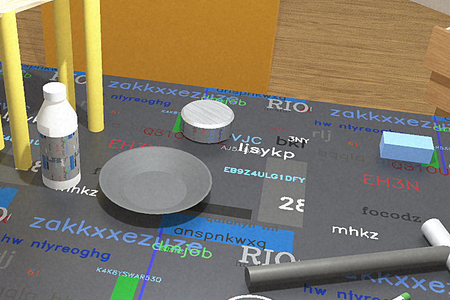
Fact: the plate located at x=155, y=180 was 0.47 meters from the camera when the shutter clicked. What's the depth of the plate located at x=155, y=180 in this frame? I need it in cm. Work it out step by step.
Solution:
Depth ≈ 47.0 cm (given)
So the depth is 47.0 cm.
